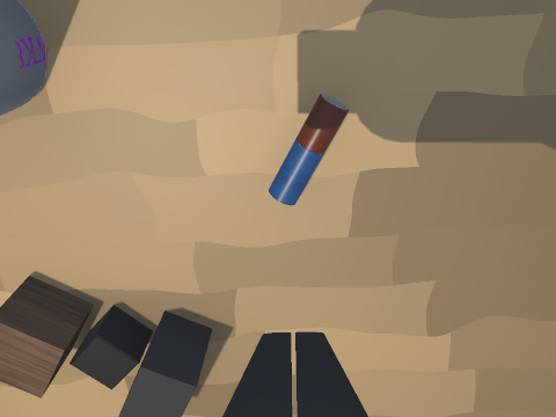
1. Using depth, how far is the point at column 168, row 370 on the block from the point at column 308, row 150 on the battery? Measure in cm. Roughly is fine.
Around 12 centimeters
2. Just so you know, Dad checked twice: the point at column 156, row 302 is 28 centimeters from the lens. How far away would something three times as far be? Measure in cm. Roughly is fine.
84 centimeters
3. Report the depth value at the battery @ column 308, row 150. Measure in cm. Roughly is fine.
Around 22 centimeters
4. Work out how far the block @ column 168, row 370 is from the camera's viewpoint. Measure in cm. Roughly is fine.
Around 25 centimeters
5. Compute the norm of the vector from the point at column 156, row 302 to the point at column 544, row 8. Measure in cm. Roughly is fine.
Around 24 centimeters
